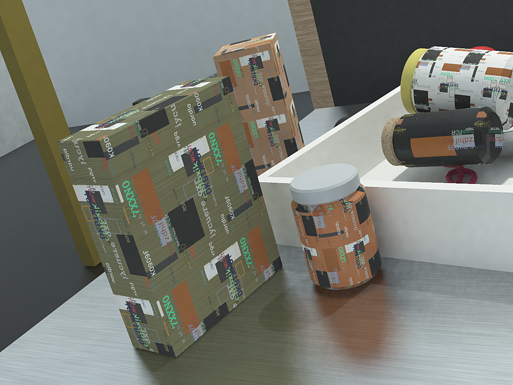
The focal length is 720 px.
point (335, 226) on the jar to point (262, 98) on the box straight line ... 270 mm.
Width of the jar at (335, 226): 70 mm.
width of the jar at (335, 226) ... 70 mm.
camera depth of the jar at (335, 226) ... 660 mm.
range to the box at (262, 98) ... 893 mm.
